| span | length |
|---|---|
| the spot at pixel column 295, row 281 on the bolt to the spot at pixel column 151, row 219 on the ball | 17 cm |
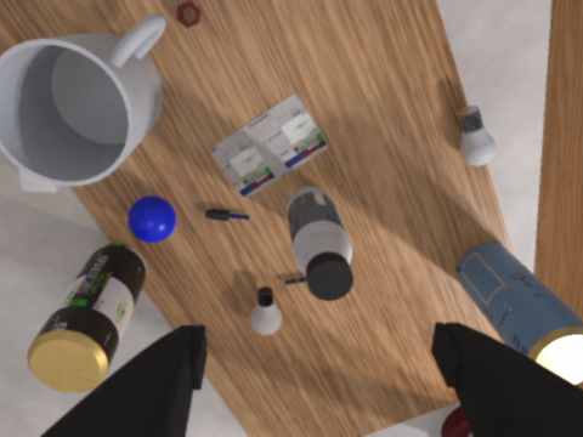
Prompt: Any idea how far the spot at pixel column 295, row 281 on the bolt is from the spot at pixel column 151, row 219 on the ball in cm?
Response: 17 cm

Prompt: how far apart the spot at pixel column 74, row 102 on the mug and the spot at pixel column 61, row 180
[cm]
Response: 11.4 cm

